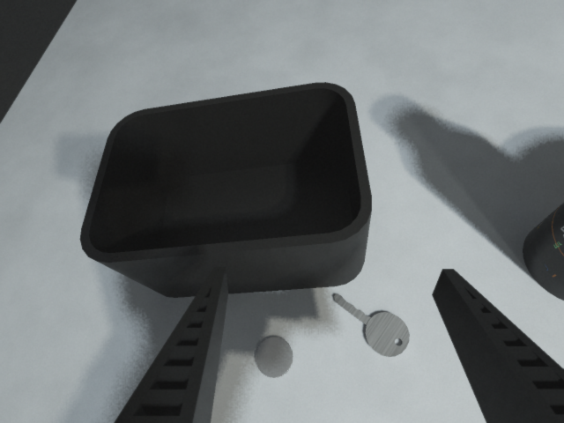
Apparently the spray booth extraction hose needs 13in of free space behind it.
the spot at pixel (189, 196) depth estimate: 10in
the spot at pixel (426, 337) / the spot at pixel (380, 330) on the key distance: 1in
